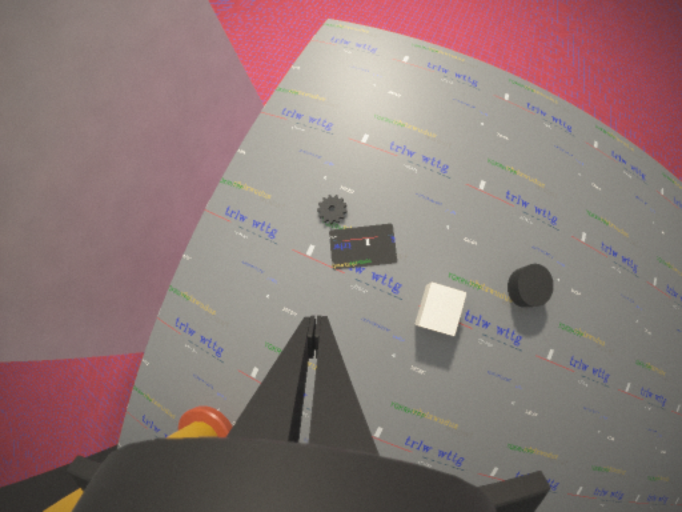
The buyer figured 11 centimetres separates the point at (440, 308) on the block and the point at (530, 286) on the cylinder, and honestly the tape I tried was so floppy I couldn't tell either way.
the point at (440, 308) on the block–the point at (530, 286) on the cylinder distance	12.6 centimetres.
